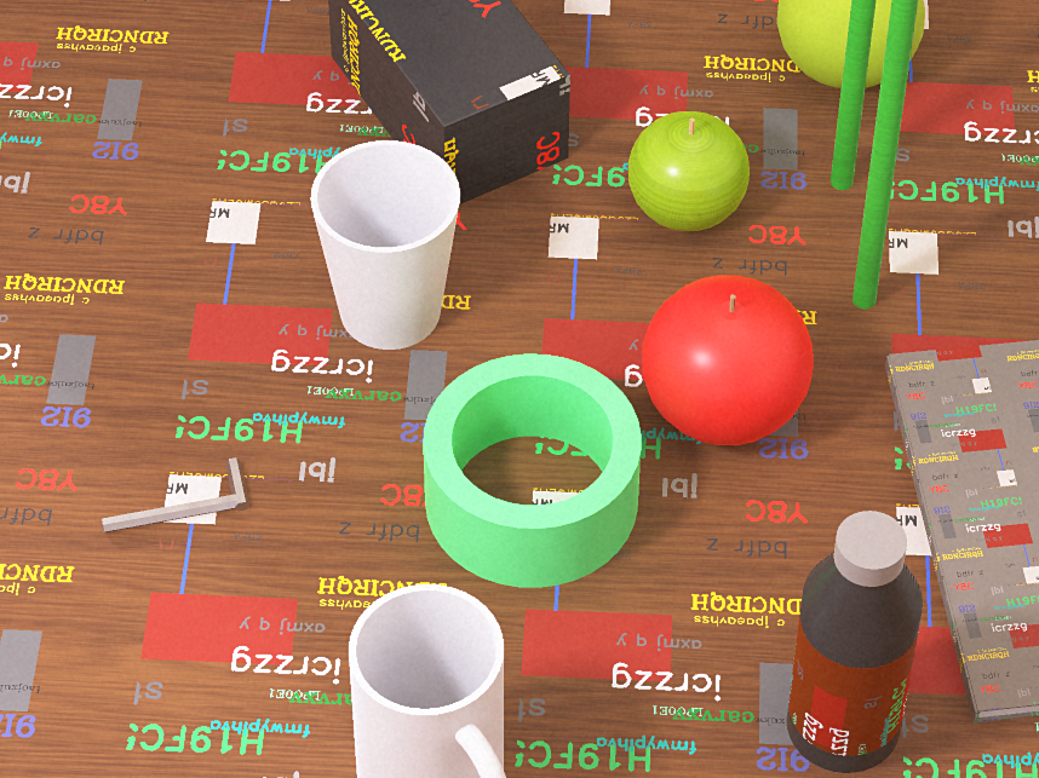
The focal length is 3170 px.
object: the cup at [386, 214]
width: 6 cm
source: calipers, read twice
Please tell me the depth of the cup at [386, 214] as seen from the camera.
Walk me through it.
True span = 6.0 cm (from the question)
Edges: (326, 260), (454, 228)
Span in pixels = √((454 − 326)² + (260 − 228)²) = 132 px
Depth = focal length × true span ÷ span in pixels = 3170 × 6.0 ÷ 132 = 144.1 cm
